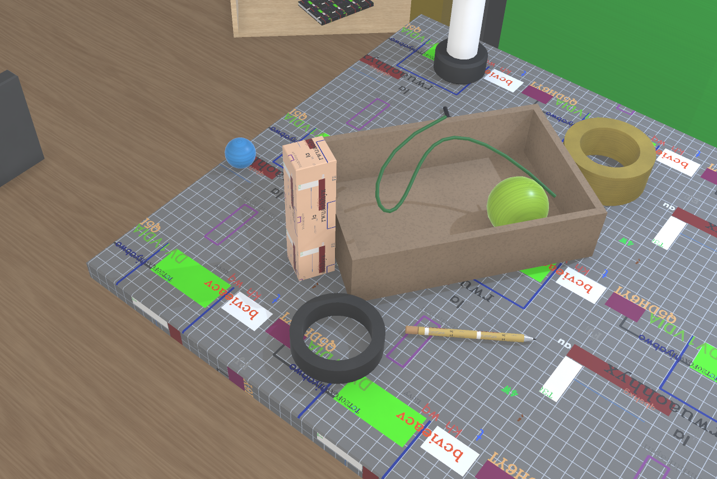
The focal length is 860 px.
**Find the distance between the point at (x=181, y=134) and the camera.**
97.5 in

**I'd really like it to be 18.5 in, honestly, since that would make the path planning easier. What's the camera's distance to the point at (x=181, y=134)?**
97.5 in

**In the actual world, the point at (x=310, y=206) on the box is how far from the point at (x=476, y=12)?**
17.3 in

